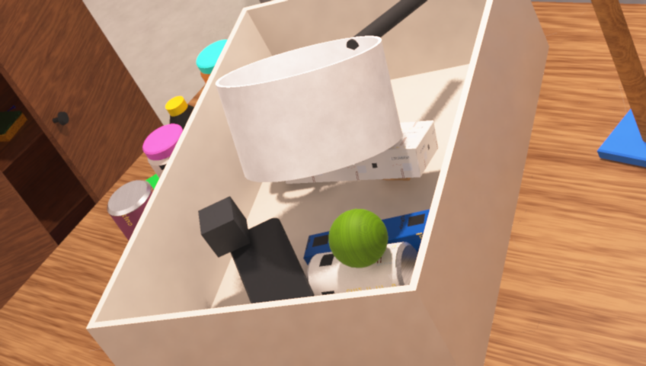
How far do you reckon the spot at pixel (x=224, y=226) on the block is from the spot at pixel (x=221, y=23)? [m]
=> 2.17 m
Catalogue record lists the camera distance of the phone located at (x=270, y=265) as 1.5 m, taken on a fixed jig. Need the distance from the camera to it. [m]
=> 1.5 m
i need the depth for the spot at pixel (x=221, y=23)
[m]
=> 3.59 m
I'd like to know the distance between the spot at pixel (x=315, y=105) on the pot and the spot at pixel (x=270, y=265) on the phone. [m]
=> 0.22 m
